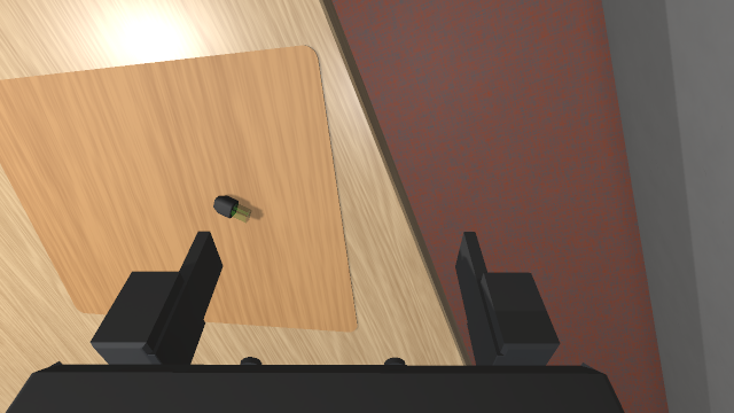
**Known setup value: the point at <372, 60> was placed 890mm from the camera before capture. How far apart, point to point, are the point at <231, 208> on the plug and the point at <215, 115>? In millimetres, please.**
82

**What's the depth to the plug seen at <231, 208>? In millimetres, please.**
342

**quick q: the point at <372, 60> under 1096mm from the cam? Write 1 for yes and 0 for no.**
1

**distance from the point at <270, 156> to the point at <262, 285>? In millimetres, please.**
143

